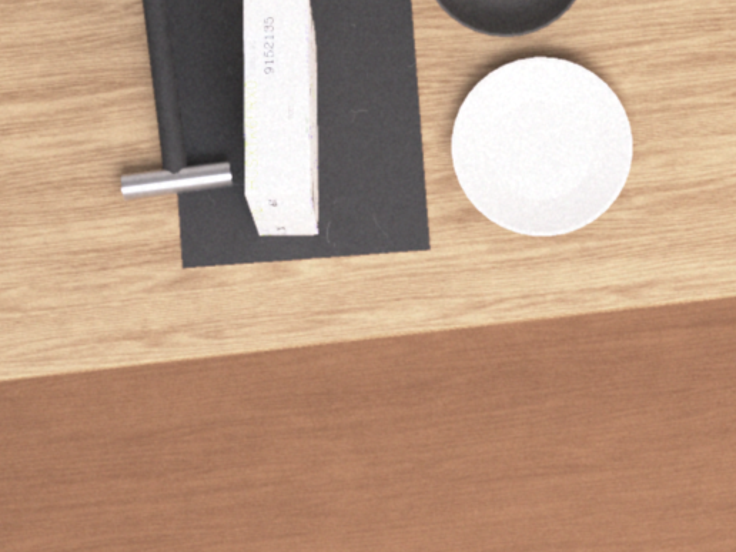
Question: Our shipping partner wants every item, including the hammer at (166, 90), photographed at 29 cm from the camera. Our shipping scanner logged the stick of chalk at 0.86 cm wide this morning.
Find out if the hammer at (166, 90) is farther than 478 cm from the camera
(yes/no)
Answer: no

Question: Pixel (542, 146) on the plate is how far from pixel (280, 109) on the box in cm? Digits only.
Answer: 39

